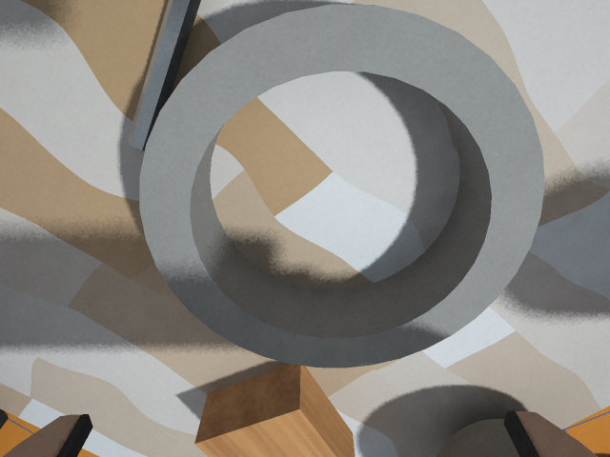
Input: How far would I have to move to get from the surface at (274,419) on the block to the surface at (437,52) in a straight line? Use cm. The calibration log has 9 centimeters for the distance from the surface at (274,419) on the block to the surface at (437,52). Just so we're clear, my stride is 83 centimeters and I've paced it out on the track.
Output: 9 centimetres
